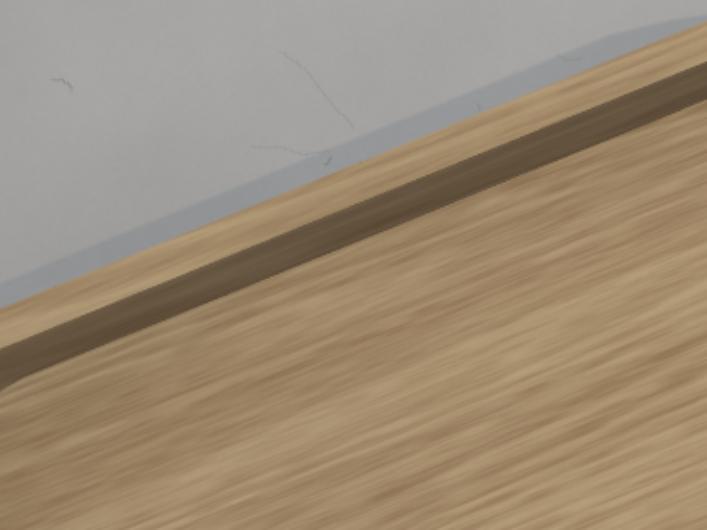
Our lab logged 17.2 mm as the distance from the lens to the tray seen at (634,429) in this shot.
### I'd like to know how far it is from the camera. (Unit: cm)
17.2 mm can't be right. It looks like about 17.2 centimetres.

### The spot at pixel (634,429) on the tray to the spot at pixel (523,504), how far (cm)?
2.3 centimetres

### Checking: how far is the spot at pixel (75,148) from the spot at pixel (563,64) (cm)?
9.3 centimetres

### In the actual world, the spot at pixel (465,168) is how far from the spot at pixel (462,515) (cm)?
5.9 centimetres

